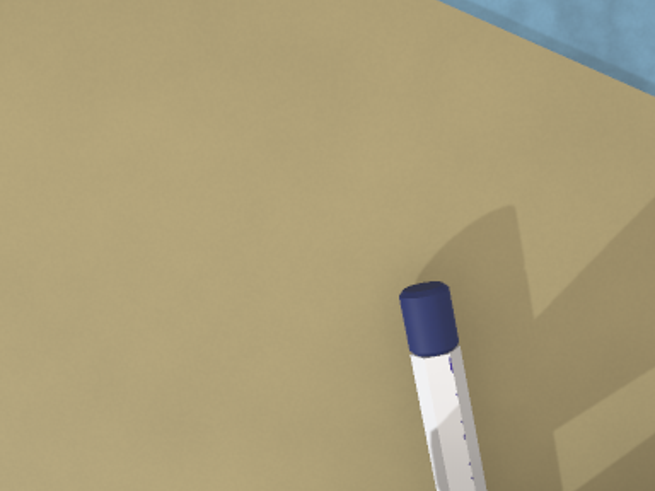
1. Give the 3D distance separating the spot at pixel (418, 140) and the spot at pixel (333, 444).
around 6.6cm
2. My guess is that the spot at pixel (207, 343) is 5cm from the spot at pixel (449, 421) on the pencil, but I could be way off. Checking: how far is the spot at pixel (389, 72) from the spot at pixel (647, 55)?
around 5cm
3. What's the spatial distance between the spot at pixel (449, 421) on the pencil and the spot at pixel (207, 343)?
around 5.2cm
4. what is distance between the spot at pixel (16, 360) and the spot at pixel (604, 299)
around 12.4cm
